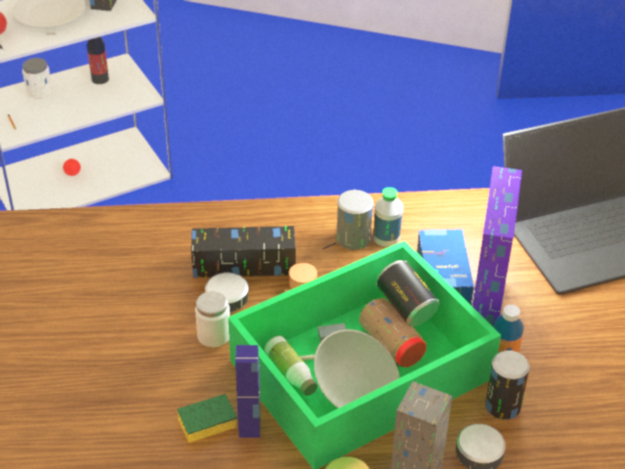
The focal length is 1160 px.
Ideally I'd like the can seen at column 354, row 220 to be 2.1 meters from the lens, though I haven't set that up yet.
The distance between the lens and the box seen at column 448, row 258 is 2.3 meters.
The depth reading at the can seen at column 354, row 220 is 2.4 meters.
